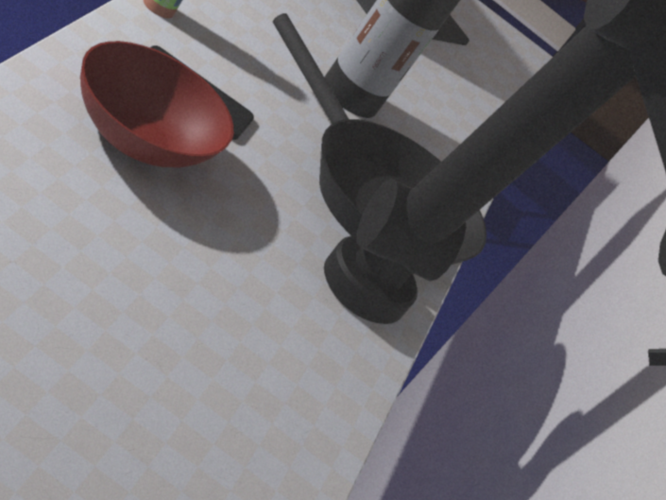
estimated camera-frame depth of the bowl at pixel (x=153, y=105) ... 137 centimeters
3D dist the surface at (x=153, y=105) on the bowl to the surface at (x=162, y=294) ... 28.9 centimeters
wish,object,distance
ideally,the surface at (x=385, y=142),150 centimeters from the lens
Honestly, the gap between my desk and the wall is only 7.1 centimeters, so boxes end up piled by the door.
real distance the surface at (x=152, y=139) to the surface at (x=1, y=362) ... 40.2 centimeters
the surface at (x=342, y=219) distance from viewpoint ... 141.9 centimeters
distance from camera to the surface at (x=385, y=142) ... 156.7 centimeters
